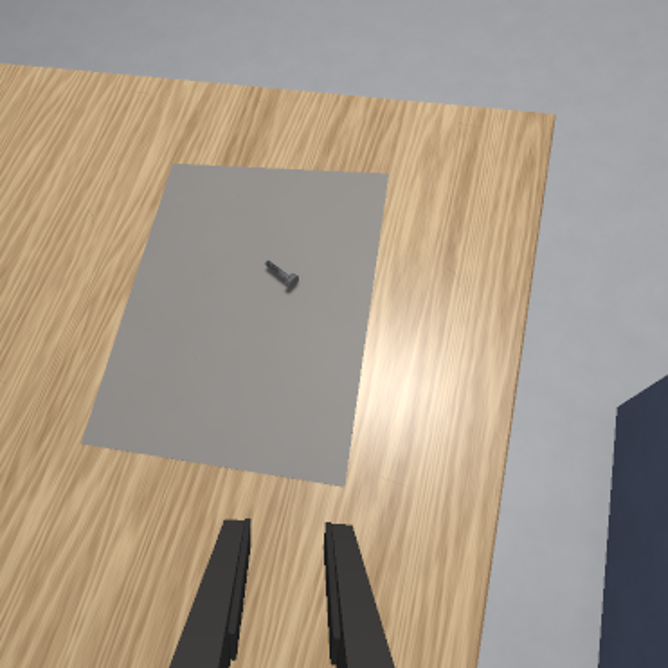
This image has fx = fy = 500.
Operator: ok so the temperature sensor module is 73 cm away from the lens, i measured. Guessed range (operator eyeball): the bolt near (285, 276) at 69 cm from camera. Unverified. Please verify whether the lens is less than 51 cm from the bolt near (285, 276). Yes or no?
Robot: yes
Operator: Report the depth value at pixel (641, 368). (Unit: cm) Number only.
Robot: 101.6
